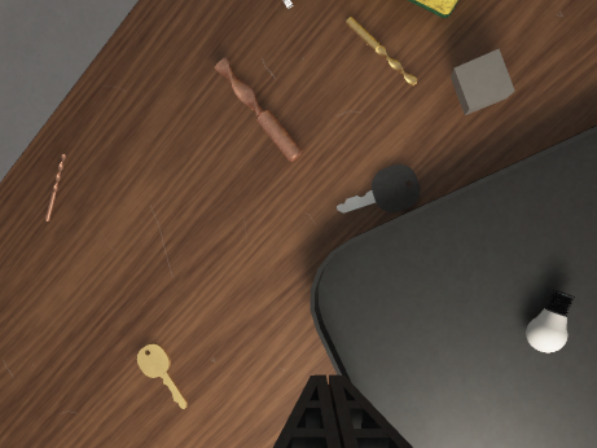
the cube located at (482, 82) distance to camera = 0.32 metres.
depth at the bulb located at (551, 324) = 0.32 metres.
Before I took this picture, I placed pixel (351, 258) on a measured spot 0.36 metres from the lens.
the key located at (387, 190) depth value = 0.35 metres.
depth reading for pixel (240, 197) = 0.37 metres.
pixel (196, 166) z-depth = 0.38 metres.
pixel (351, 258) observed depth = 0.36 metres.
